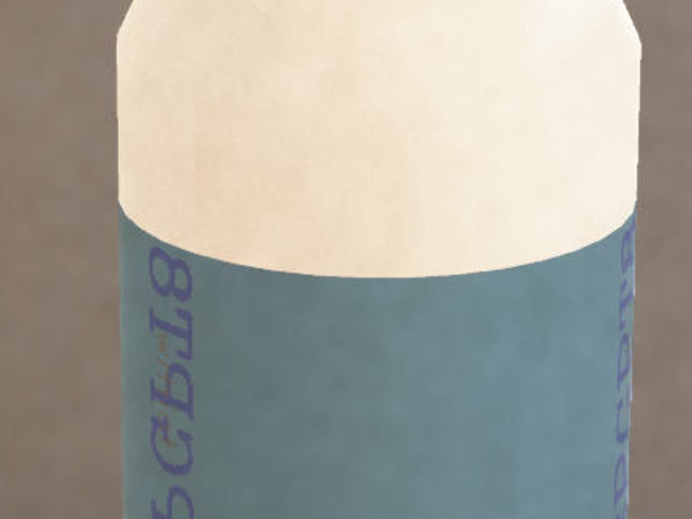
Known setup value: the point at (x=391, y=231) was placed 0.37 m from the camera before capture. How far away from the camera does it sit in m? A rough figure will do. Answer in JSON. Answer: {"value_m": 0.37}
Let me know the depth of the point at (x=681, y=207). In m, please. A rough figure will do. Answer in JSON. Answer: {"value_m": 0.53}
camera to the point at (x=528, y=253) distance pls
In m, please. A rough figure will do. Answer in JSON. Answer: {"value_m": 0.37}
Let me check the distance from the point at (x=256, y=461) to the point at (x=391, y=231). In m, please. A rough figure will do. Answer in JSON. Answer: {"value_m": 0.03}
